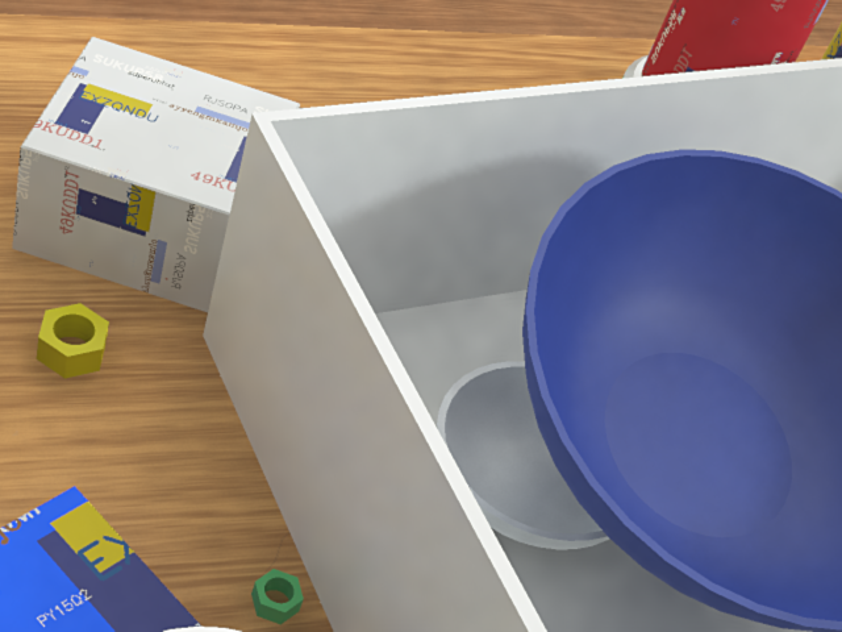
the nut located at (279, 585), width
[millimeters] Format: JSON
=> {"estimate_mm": 18}
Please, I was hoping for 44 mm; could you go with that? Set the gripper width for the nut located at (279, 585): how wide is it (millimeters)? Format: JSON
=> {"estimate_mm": 18}
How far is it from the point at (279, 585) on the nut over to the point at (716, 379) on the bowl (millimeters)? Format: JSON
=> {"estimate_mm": 201}
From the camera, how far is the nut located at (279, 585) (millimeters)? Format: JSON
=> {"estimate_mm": 534}
